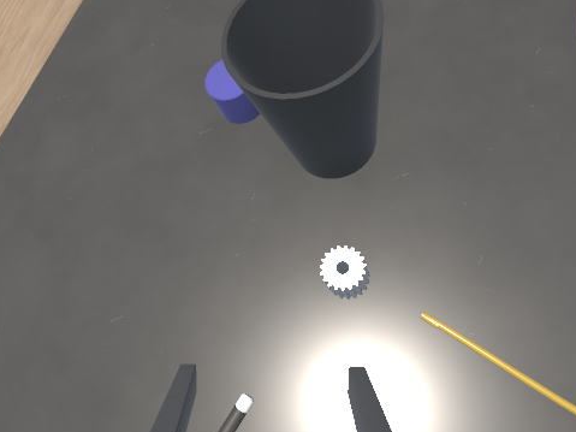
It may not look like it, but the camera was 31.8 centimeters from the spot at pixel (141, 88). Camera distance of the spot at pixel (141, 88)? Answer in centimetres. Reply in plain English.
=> Depth: 31.8 cm.
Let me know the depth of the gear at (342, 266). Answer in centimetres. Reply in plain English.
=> Depth: 23 cm.
